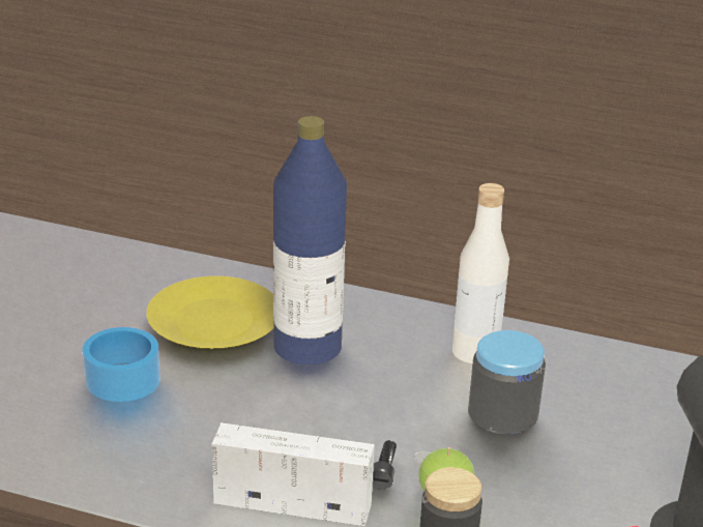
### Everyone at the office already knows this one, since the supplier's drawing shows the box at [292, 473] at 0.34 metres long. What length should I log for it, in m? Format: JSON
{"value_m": 0.34}

